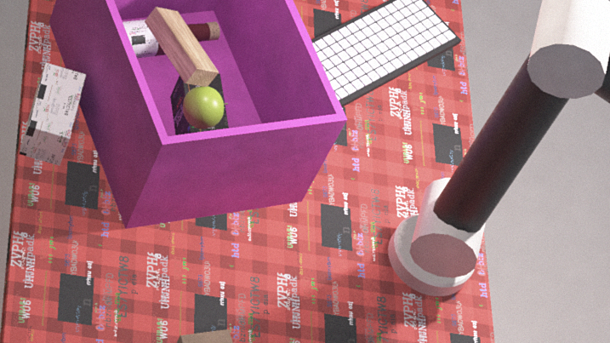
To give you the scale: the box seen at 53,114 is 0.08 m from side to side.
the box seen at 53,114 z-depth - 3.51 m
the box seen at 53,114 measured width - 0.08 m
